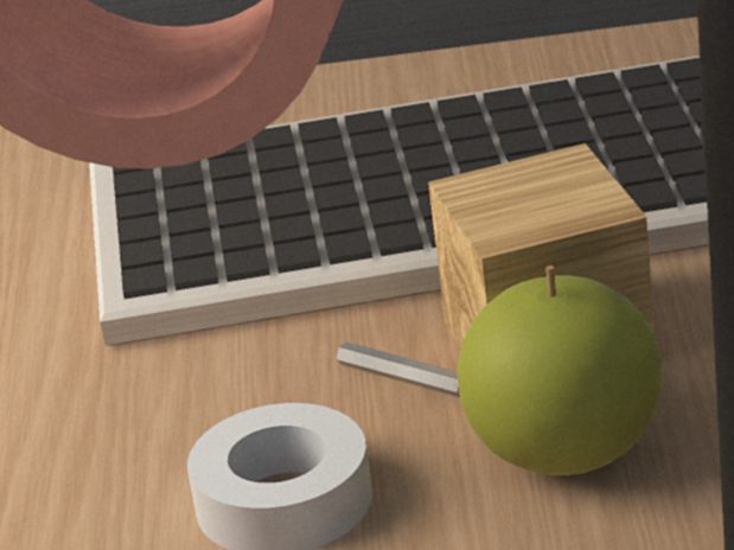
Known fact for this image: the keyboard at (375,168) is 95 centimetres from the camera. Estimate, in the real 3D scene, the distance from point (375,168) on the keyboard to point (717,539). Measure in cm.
25.3
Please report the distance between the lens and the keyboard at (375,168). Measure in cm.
95
